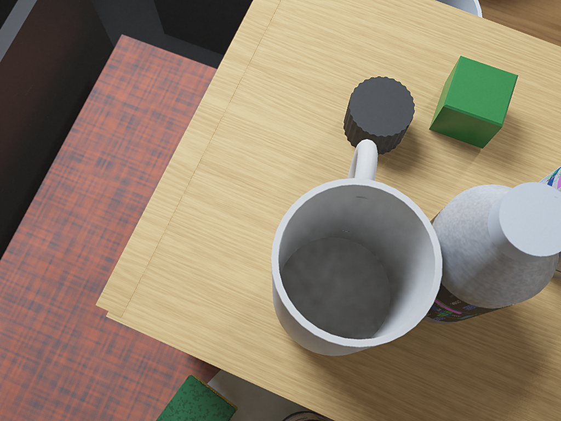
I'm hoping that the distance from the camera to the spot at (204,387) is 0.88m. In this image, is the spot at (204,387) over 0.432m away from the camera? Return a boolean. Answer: true
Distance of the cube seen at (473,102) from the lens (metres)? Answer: 0.36m
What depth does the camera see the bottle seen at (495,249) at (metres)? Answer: 0.245m
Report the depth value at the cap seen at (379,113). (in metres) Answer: 0.364m
